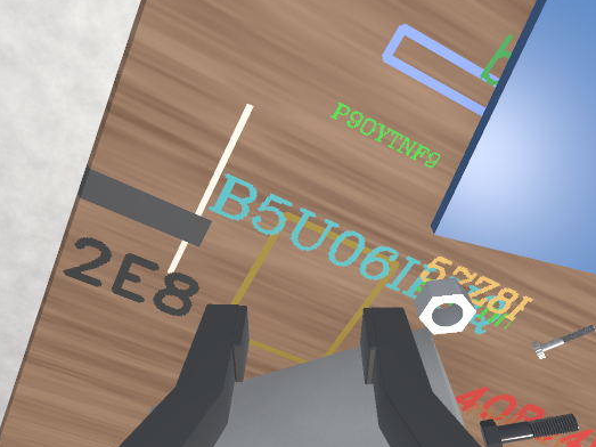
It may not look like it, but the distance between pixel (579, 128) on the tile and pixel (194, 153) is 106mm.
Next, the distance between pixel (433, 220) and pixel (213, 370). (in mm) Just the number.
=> 83
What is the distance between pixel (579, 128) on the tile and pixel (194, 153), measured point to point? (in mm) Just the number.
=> 106
